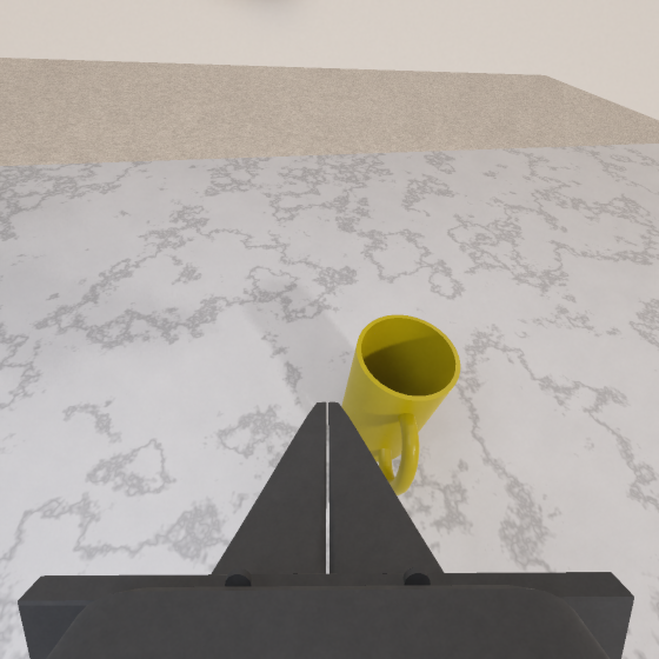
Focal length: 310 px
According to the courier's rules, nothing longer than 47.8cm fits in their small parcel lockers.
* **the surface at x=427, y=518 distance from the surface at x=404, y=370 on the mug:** 11.4cm
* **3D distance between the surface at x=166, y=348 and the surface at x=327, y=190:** 39.3cm
